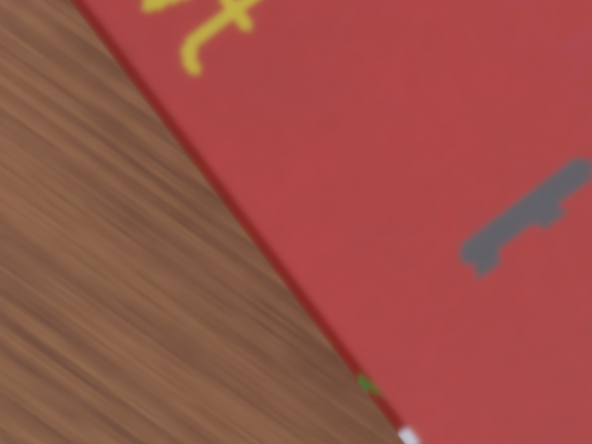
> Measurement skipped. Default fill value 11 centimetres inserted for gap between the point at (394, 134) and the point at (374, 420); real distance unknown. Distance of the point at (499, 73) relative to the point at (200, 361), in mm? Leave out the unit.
211
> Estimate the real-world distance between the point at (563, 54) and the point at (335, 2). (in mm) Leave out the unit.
16
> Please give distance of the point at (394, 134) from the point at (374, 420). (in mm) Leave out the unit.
208
